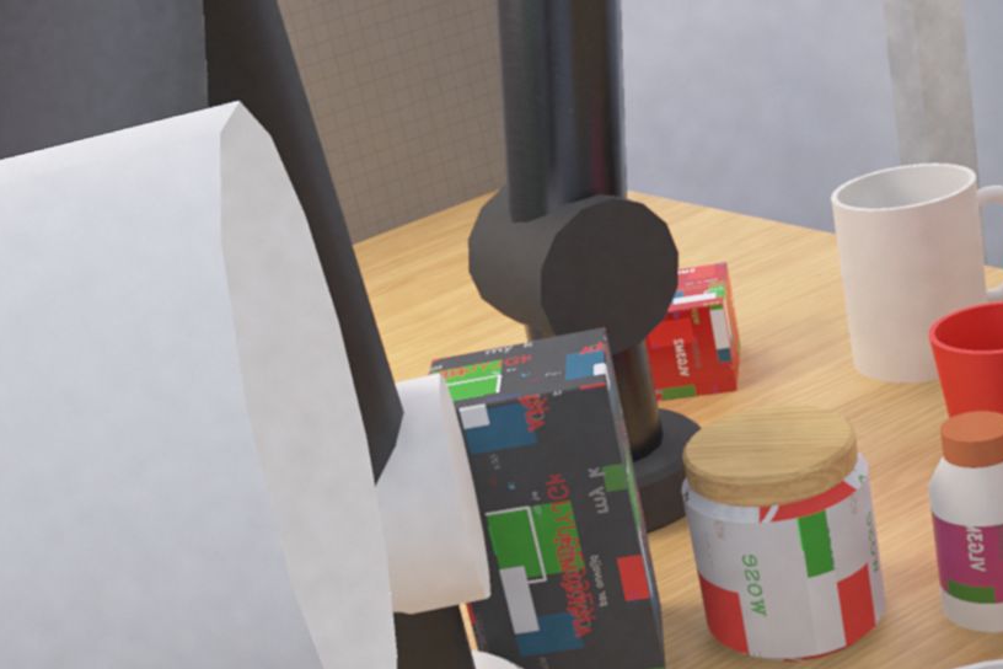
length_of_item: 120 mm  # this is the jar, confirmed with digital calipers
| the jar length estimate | 120 mm. |
